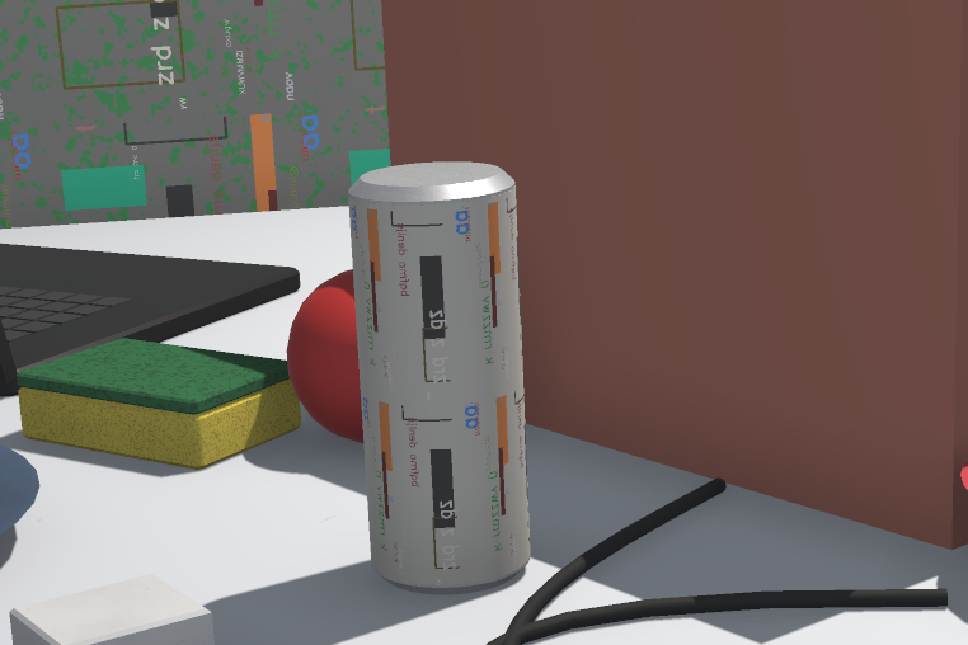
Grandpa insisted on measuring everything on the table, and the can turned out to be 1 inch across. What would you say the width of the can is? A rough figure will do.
You said it's 1 inch.
